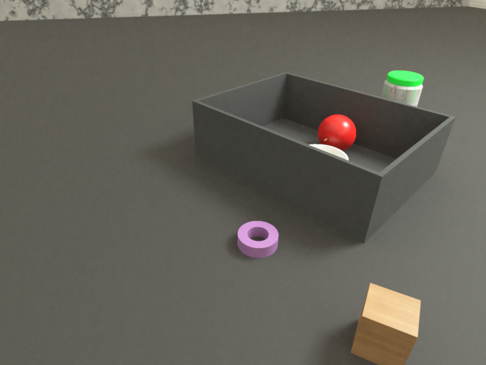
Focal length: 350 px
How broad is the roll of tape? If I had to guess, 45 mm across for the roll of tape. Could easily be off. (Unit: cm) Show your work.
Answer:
Depth ≈ 51.3 cm
Edges: (238, 239), (277, 239)
Span in the image = 277 − 238 = 39 px
True span = depth × span in the image / focal length = 51.3 × 39 / 350 = 5.7 cm
